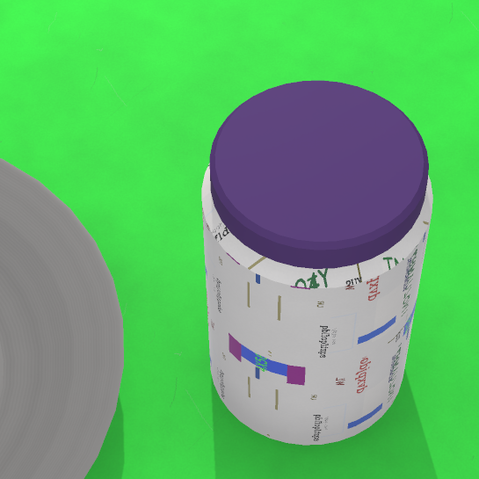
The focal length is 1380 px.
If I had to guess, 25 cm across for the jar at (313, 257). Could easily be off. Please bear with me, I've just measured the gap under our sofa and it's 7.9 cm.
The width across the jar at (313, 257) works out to 8.1 cm.
